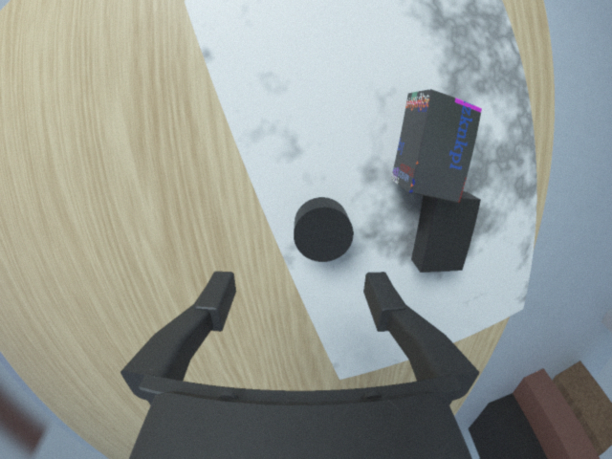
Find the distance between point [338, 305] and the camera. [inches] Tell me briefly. The range from the camera to point [338, 305] is 9.2 inches.
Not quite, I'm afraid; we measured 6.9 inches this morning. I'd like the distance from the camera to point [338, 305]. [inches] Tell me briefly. The z-distance from the camera to point [338, 305] is 6.9 inches.
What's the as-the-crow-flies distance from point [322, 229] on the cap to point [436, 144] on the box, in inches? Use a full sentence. From point [322, 229] on the cap to point [436, 144] on the box it is 2.7 inches.
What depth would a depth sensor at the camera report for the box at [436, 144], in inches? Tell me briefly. The camera depth at the box at [436, 144] is 4.2 inches.
